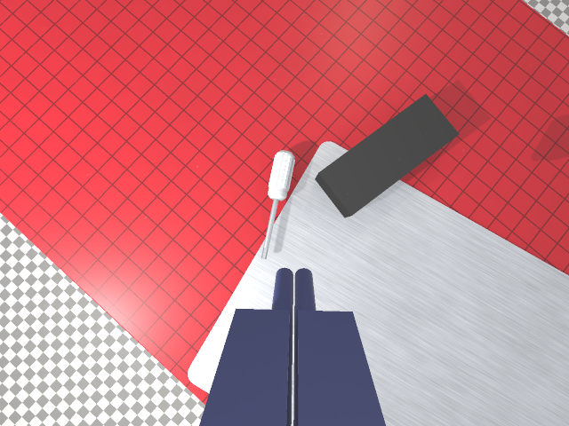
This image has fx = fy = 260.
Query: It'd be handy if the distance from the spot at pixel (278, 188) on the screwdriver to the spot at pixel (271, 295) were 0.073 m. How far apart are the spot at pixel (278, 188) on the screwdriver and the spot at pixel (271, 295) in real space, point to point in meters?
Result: 0.097
